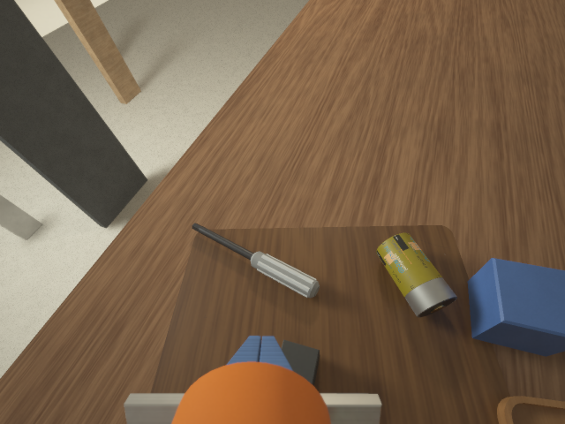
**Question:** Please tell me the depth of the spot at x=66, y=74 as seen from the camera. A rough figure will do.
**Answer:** 119 cm.

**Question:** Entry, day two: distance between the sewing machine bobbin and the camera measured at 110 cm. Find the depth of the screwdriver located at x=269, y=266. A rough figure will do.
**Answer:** 25 cm.

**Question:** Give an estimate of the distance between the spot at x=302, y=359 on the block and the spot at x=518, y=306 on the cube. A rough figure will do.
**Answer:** 15 cm.

